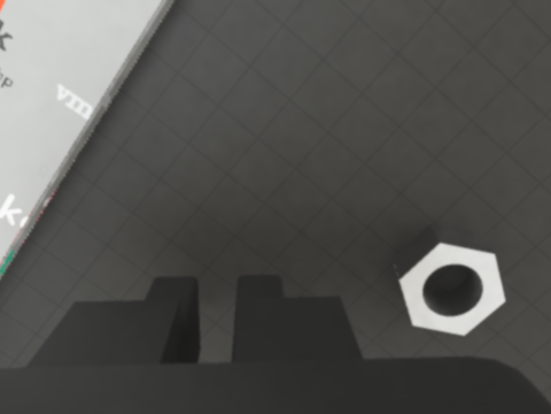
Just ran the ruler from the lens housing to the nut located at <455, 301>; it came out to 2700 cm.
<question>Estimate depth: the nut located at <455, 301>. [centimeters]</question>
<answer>That 2700 cm doesn't fit this picture. I'd estimate 16.6 cm.</answer>
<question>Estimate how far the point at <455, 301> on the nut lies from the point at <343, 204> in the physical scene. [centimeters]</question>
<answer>Approx. 4.3 cm</answer>
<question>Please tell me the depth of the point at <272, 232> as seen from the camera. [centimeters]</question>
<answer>Approx. 16.8 cm</answer>
